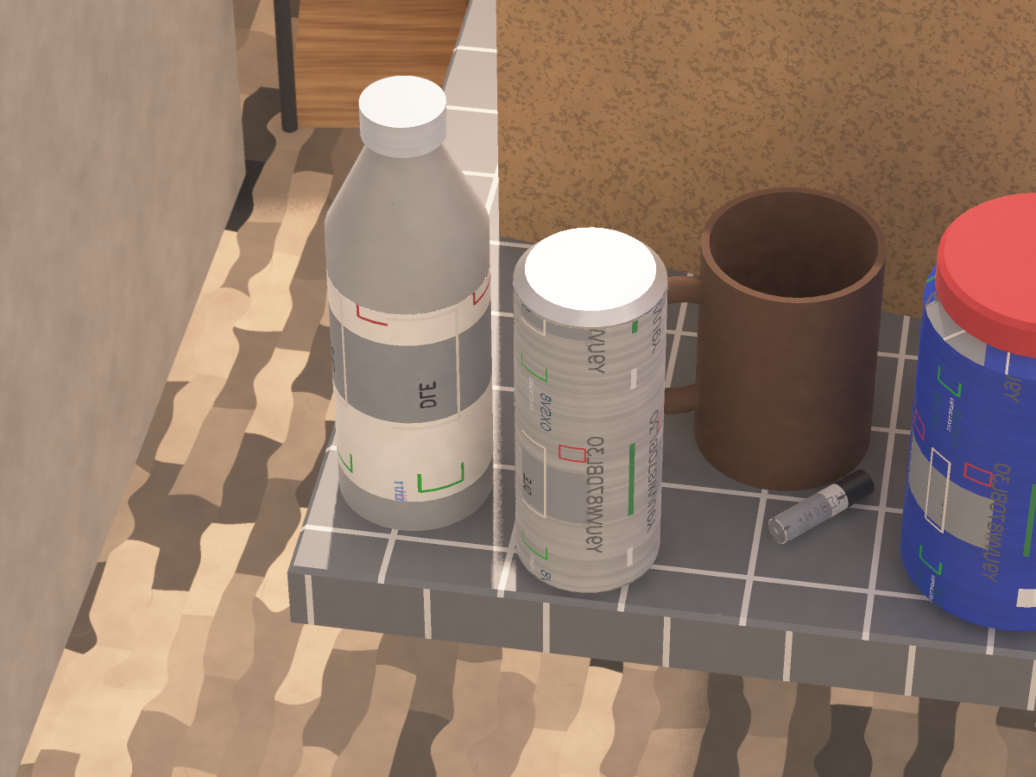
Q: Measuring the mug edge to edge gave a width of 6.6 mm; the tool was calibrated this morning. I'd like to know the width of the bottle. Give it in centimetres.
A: Approx. 5.8 centimetres
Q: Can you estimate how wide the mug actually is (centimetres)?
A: Roughly 6.6 centimetres. The 6.6 mm figure must have the wrong number or unit.
